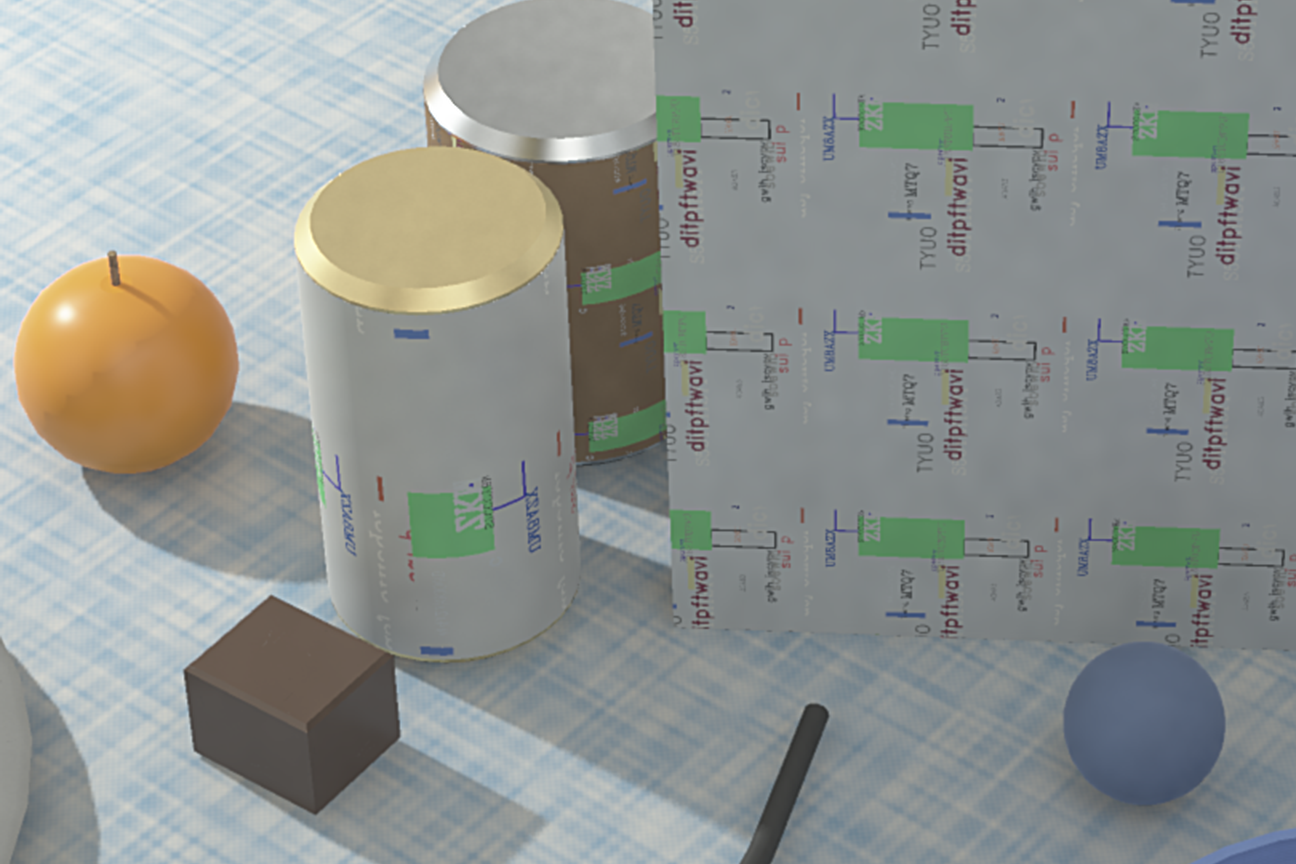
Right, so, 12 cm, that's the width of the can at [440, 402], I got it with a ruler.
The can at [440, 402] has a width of 12 cm.
